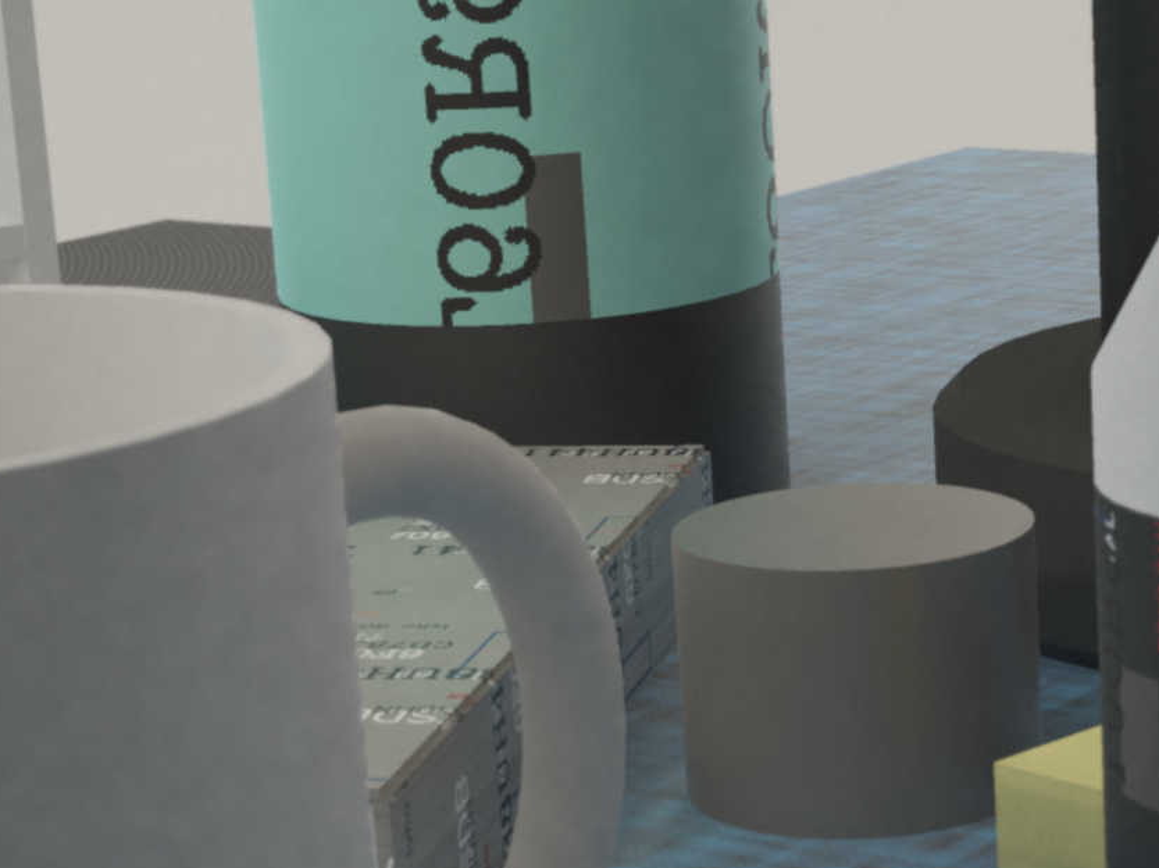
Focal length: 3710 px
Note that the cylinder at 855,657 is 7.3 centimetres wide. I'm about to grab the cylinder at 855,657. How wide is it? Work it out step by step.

True span ≈ 7.3 cm, as given
There's nothing to calculate: the width is 7.3 cm.
